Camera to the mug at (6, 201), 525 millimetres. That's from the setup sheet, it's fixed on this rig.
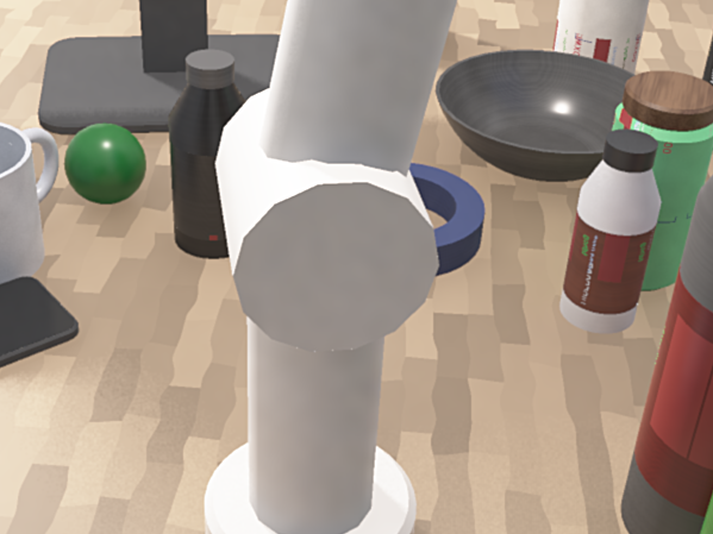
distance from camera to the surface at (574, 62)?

709 millimetres.

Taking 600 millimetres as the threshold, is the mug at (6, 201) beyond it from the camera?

No

